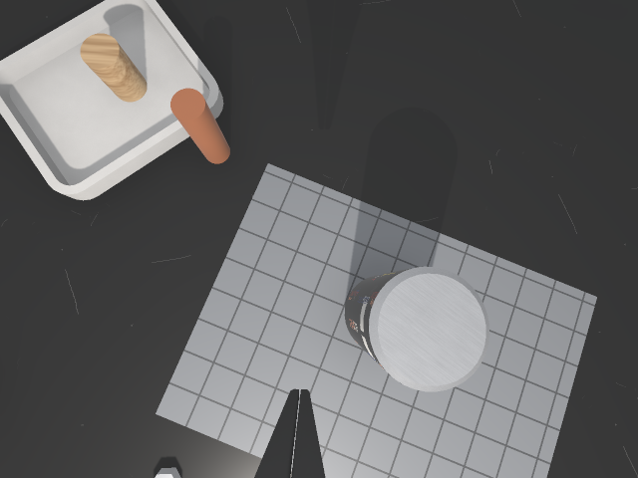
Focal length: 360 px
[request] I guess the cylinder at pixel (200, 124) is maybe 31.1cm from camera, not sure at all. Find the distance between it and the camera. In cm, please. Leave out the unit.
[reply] 25
